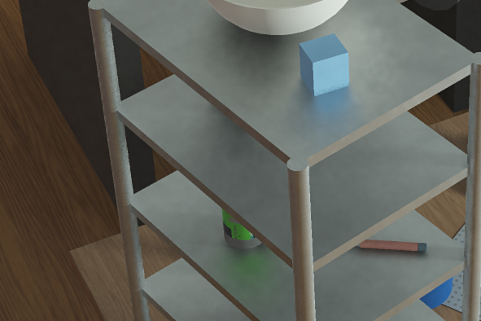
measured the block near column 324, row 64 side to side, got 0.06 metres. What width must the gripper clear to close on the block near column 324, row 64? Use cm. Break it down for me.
Physical size: about 6.0 cm (as stated)
Answer: 6.0 cm
